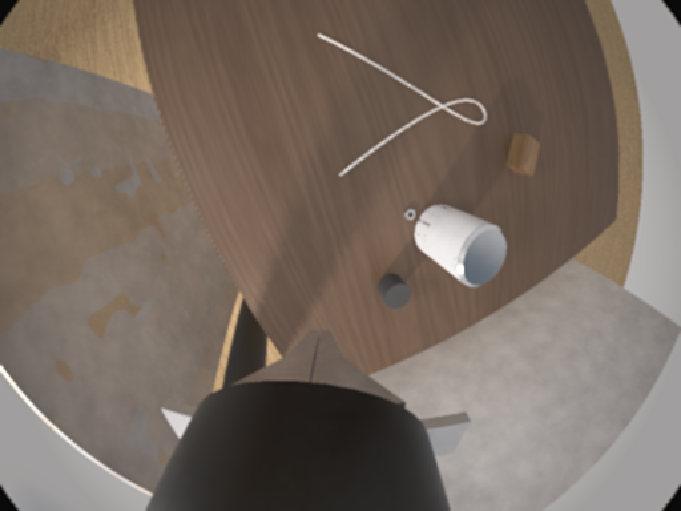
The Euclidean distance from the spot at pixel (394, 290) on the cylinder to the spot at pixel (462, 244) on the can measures 11.9cm.
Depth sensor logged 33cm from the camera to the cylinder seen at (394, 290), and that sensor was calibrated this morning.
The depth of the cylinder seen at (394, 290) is 33cm.
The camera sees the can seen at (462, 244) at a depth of 24cm.
